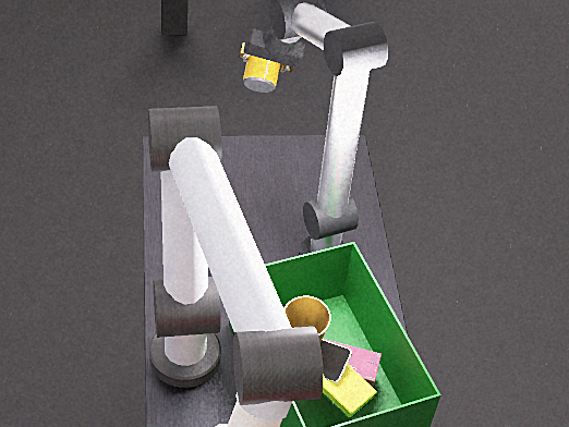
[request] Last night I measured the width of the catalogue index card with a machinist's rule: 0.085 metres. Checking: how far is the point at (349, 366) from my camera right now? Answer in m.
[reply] 2.05 metres
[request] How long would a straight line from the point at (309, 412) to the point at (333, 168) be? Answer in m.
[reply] 0.47 metres
